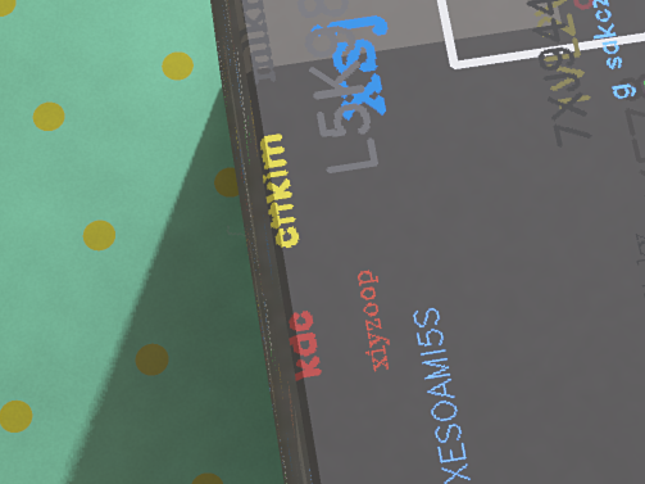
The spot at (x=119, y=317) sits 0.533 meters from the camera.
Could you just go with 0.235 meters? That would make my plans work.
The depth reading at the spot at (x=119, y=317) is 0.533 meters.
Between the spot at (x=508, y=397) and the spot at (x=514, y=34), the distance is 0.04 meters.
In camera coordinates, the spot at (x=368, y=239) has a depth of 0.225 meters.
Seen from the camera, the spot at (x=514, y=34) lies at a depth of 0.233 meters.
